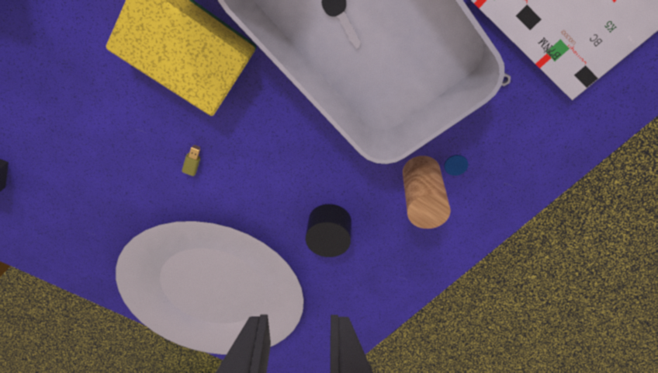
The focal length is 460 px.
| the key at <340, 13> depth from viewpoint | 37 cm |
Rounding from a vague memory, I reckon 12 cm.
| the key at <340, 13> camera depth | 37 cm |
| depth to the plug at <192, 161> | 46 cm |
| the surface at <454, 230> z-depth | 50 cm |
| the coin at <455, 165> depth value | 45 cm |
